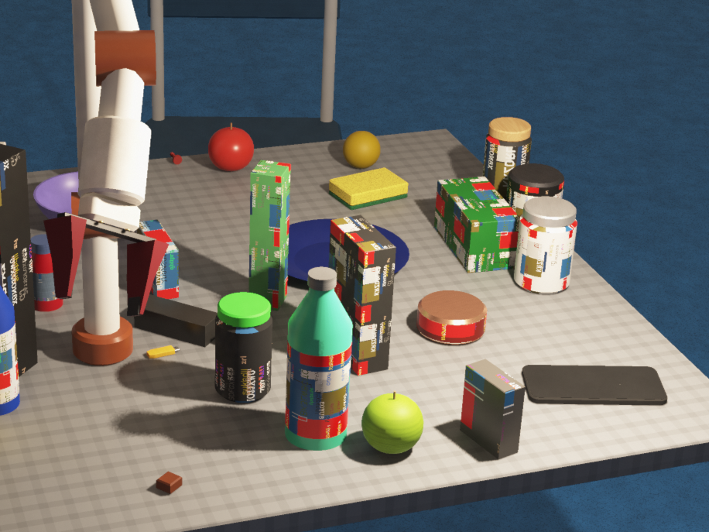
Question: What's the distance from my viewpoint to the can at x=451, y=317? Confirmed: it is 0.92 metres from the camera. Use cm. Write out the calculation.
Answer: Depth = 92.0 cm, as given
Answer: 92.0 cm
